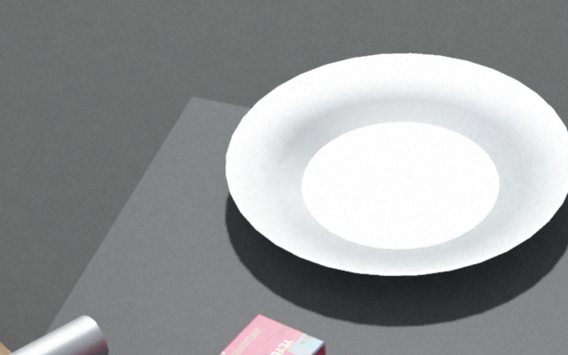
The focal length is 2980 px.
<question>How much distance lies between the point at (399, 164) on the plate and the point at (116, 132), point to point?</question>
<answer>0.17 meters.</answer>
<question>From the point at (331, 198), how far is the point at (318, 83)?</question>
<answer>0.09 meters.</answer>
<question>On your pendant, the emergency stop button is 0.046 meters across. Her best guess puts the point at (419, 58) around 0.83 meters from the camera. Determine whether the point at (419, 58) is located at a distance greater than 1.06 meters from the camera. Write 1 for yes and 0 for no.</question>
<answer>1</answer>
